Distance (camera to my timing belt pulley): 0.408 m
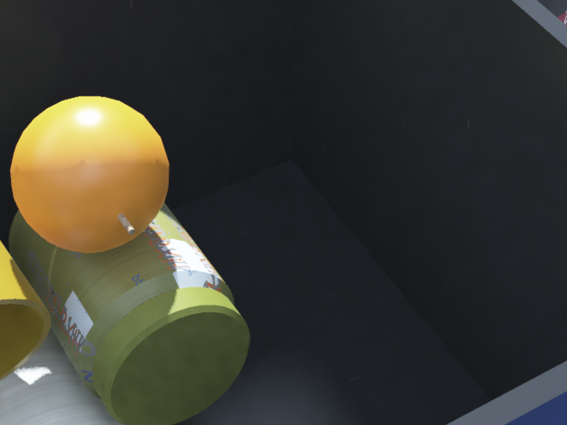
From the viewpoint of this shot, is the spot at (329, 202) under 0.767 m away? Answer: yes
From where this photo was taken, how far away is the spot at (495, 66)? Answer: ~0.458 m
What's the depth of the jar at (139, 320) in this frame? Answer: ~0.459 m
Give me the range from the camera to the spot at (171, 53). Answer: ~0.58 m
